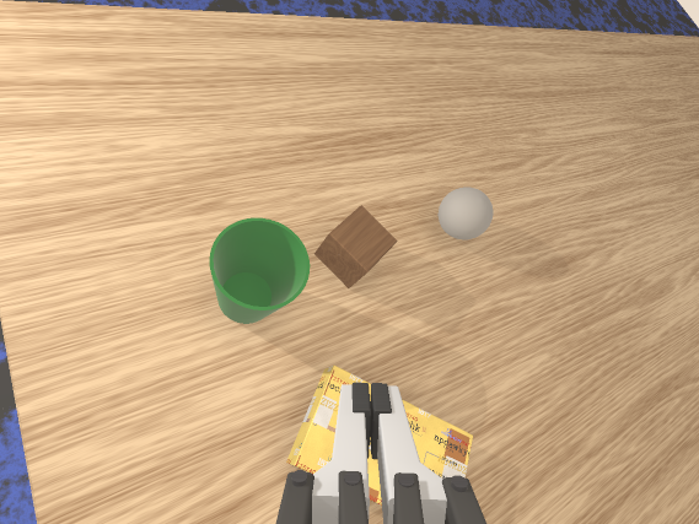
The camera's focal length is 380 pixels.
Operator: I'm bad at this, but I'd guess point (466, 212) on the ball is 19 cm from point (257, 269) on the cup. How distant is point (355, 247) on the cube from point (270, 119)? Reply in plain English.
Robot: Roughly 22.7 cm in a straight line.
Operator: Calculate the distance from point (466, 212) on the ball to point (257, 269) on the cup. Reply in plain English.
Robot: My estimate is 26.8 cm.
